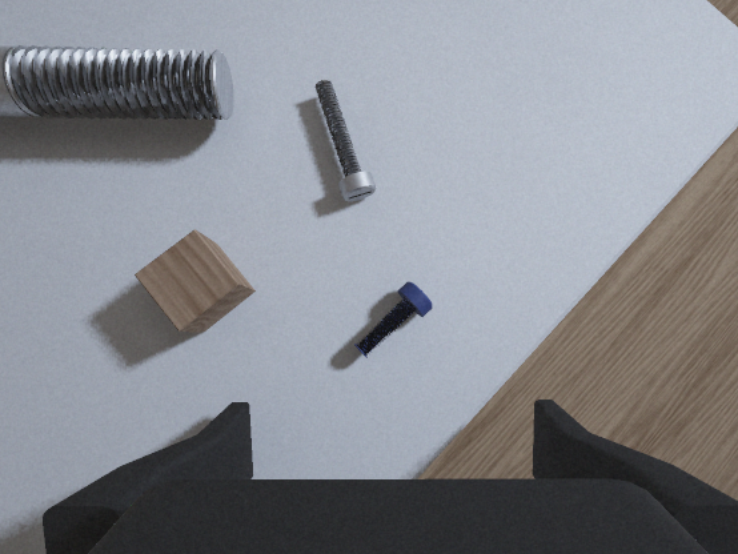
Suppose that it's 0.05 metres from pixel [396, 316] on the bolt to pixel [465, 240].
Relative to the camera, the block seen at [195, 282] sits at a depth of 0.16 metres.
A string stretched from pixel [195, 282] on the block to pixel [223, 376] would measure 0.05 metres.
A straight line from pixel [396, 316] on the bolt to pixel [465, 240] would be 0.05 metres long.
